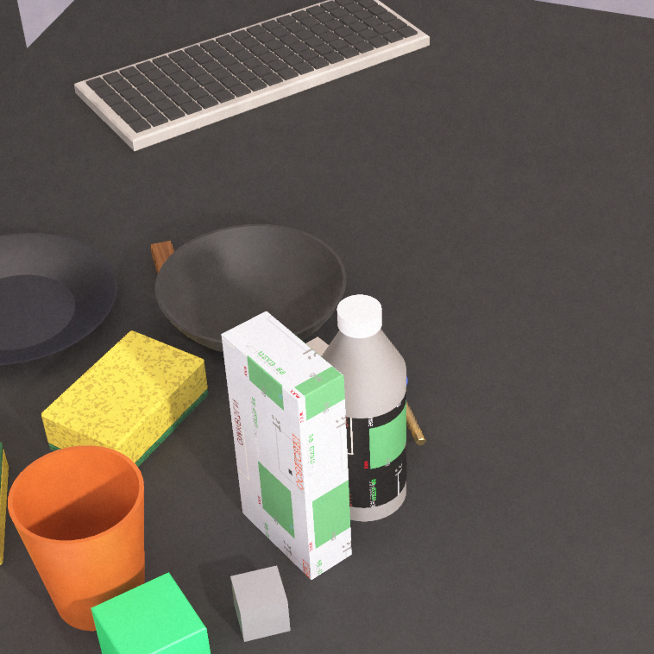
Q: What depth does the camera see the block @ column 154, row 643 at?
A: 91.5 cm
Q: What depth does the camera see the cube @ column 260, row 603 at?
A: 96.9 cm
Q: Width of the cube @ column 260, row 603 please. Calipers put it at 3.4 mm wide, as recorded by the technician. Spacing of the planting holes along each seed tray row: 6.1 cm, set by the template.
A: I think there's been a mix-up: it looks like 3.4 cm, not 3.4 mm.
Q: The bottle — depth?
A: 98.8 cm
